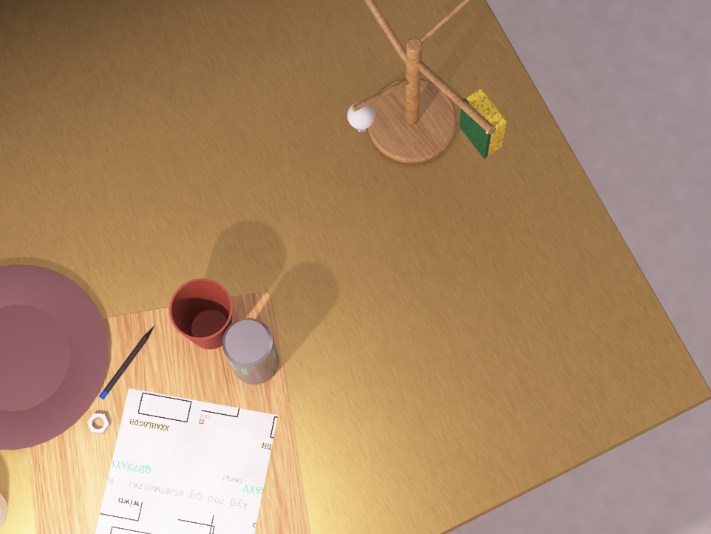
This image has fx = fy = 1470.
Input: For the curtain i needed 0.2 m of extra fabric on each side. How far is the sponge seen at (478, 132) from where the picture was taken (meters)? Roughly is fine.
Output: approx. 1.9 m
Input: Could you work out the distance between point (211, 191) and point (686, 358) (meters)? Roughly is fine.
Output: approx. 0.7 m
